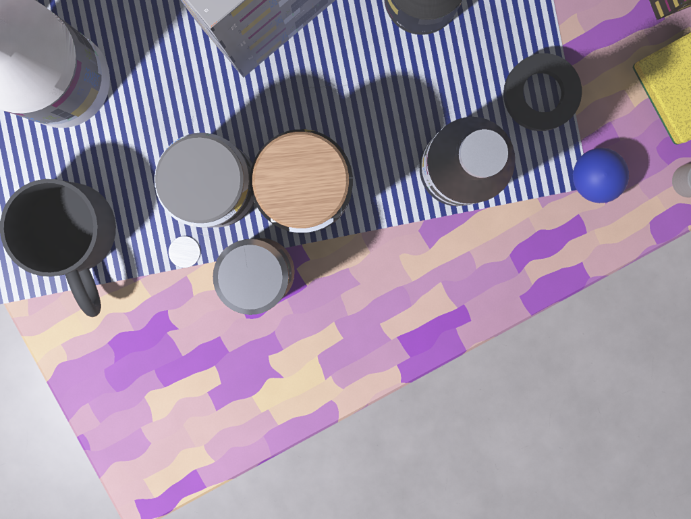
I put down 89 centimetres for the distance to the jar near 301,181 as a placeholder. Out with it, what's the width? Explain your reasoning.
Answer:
Depth ≈ 105.1 cm
Opposite edges: (250, 180), (352, 180)
Size in pixels = 352 - 250 = 102 px
Focal length ≈ 1510 px
True size = depth · size in pixels / focal length = 105.1 · 102 / 1510 = 7.1 cm
